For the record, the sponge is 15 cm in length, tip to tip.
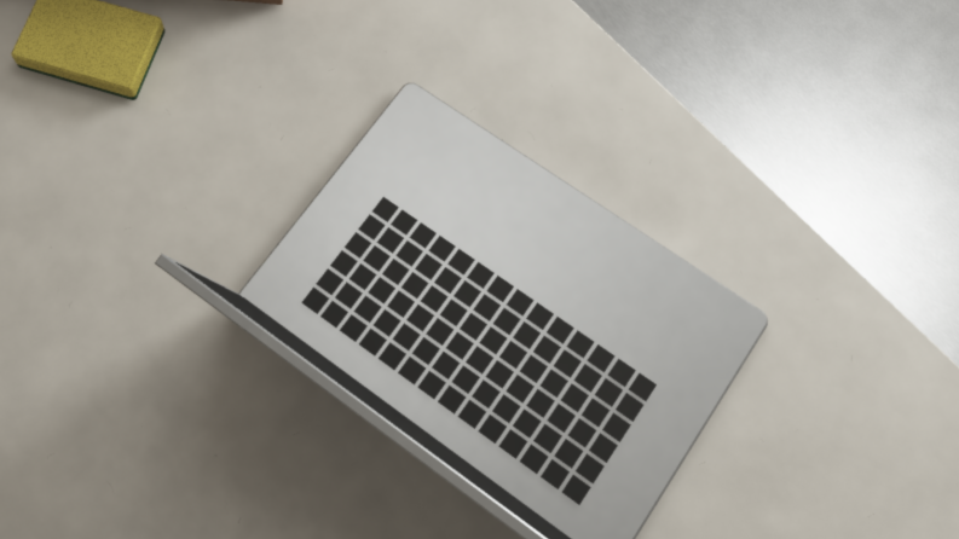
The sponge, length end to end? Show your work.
True size ~ 15.0 cm (from the question)
There's nothing to calculate: the length is 15.0 cm.
